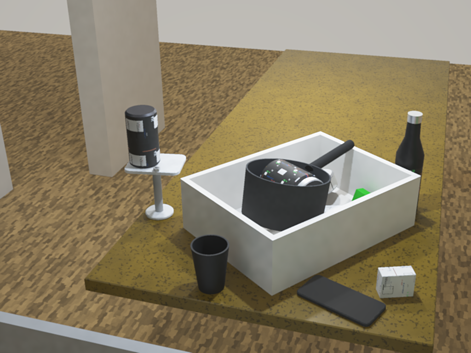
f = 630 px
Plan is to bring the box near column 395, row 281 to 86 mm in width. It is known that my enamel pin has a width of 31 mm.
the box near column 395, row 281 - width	67 mm
